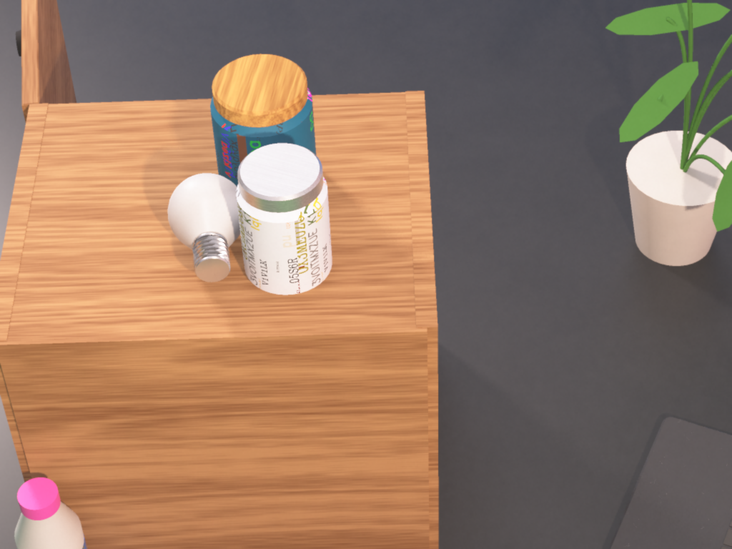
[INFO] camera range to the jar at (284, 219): 118.6 cm
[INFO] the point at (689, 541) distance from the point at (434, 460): 24.3 cm
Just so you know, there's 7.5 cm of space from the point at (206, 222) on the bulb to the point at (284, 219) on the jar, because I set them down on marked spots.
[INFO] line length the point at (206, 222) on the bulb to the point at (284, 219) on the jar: 7.5 cm
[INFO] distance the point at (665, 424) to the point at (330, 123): 40 cm
